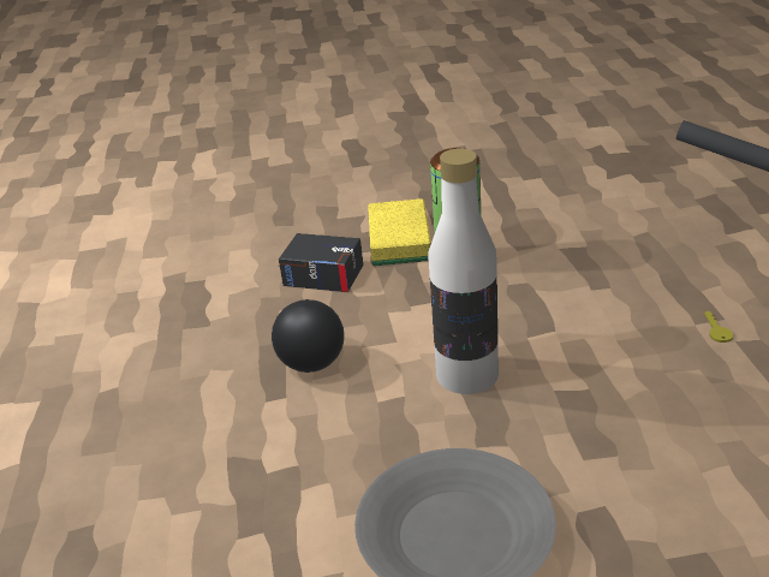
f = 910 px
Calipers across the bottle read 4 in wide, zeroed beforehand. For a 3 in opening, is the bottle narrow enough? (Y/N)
N.
